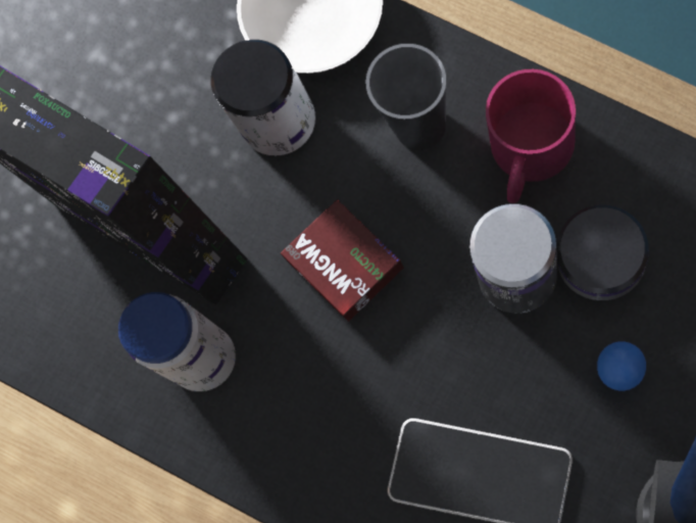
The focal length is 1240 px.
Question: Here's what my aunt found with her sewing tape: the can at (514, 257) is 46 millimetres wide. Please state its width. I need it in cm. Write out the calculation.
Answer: Real span ~ 4.6 cm (from the question)
Answer: 4.6 cm
